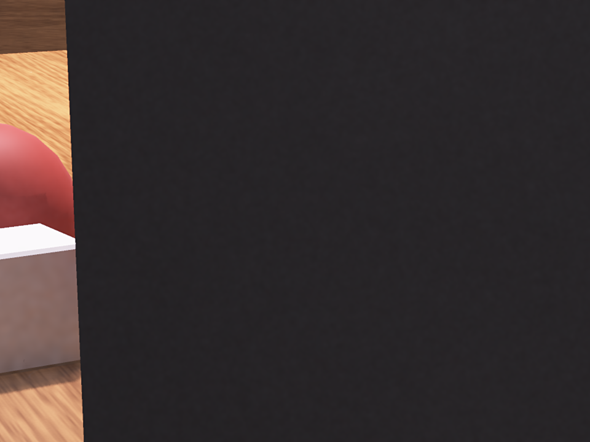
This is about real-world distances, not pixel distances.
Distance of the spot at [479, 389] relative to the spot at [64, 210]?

15.8 inches

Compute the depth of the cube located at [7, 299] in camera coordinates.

25 inches

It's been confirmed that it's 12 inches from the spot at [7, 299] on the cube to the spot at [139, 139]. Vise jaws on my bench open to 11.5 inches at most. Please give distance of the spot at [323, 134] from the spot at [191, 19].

1.3 inches

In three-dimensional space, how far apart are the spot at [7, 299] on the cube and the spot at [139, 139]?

12 inches

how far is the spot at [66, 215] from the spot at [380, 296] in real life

15.5 inches

